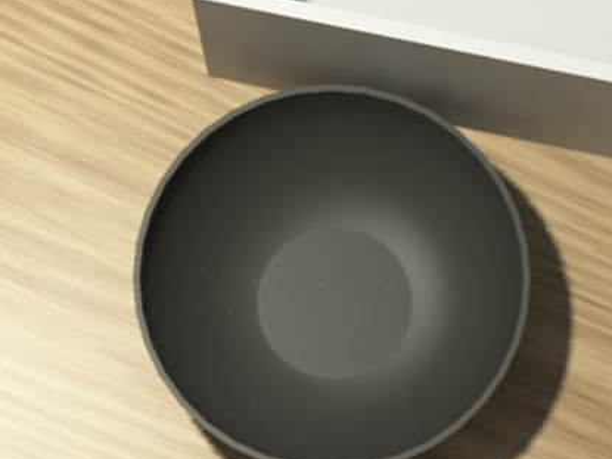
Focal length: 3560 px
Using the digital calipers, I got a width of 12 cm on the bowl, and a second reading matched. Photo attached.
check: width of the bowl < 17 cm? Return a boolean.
true
